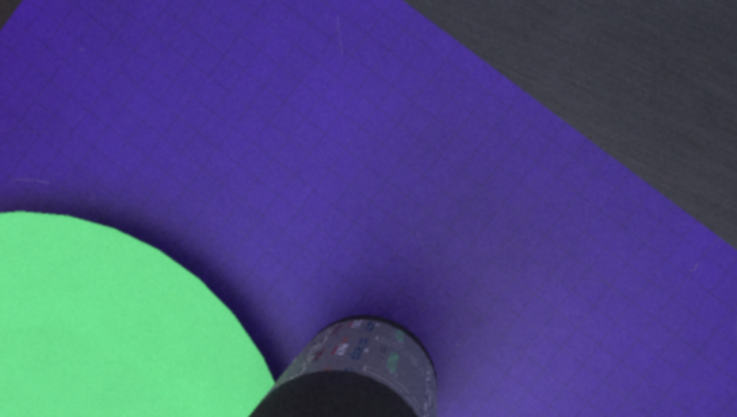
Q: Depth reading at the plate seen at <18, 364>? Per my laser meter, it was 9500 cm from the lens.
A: It looks closer to 42.5 cm, so I'd double-check that 9500 cm.
